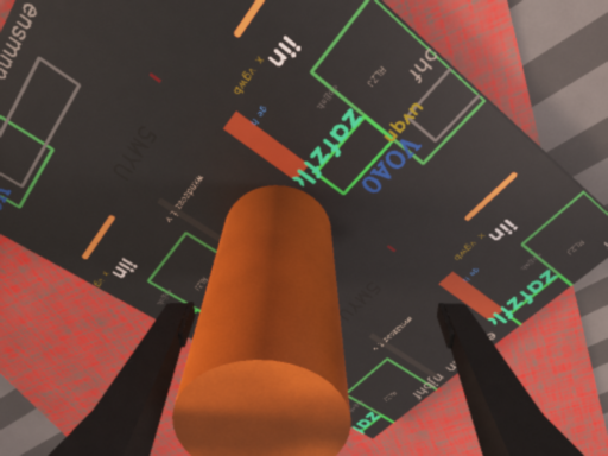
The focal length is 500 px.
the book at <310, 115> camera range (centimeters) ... 16.7
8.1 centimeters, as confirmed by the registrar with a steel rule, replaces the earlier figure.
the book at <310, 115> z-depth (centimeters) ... 8.1
